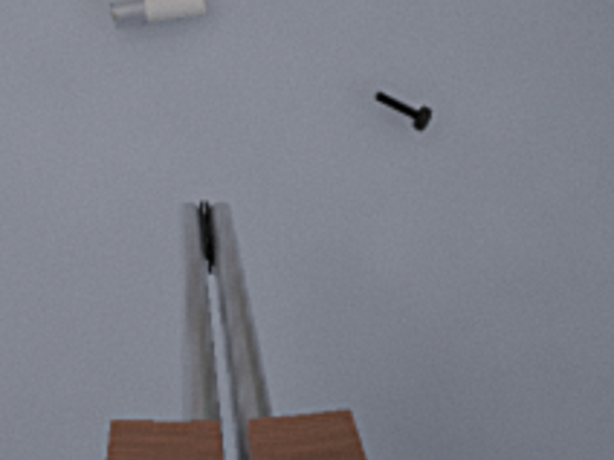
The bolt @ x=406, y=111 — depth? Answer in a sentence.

It's 27.5 cm away.

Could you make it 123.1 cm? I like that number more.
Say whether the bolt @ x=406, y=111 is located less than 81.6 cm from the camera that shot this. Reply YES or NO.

YES

